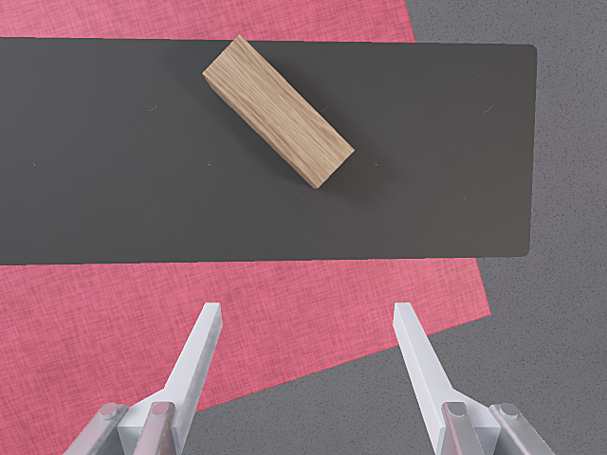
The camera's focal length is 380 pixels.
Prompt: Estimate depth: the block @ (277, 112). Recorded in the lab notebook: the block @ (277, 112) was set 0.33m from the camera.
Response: 0.33m.

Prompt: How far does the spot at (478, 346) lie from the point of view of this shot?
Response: 1.39m.

